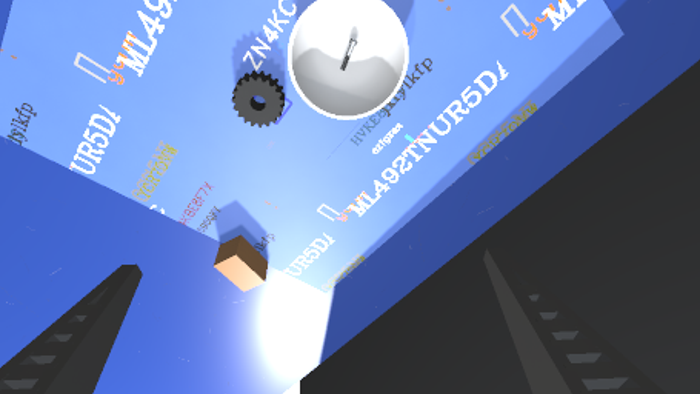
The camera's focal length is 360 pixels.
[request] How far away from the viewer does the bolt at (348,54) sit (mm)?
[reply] 294 mm.
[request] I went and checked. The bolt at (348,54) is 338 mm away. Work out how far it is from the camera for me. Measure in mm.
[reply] 338 mm.
